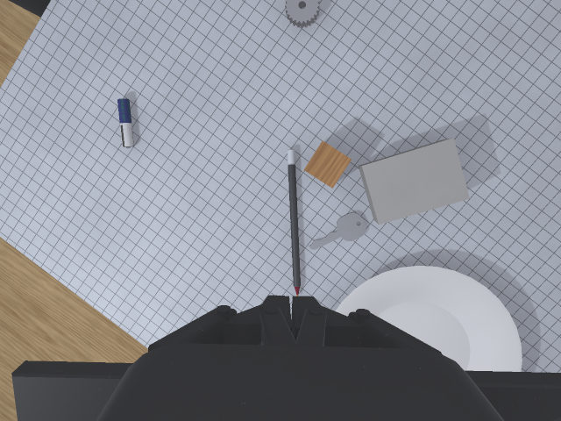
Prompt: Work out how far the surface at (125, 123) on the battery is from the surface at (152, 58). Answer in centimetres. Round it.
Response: 7

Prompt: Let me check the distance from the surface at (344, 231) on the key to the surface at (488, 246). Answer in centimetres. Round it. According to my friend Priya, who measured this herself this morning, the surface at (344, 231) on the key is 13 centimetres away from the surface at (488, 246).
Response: 13

